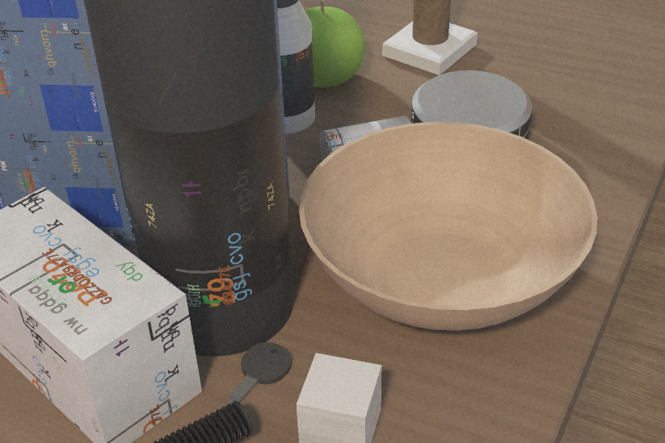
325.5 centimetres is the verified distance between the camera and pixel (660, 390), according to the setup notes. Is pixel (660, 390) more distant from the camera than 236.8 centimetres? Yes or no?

Yes.

